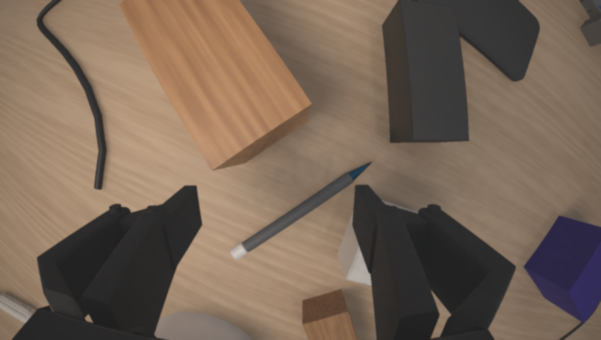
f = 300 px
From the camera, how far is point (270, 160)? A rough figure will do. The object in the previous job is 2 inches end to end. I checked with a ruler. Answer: about 7 inches
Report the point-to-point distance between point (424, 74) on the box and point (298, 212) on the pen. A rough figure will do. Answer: about 4 inches
